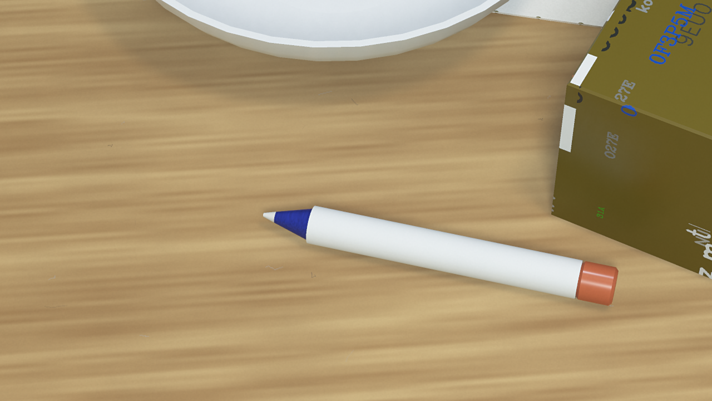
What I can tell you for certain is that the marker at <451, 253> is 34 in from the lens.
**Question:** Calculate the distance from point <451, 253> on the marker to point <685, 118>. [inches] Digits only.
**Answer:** 5

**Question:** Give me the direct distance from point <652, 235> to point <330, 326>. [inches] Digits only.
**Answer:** 6.1

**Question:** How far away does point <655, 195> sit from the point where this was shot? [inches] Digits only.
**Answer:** 33.4

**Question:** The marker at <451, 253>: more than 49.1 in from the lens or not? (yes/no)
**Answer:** no

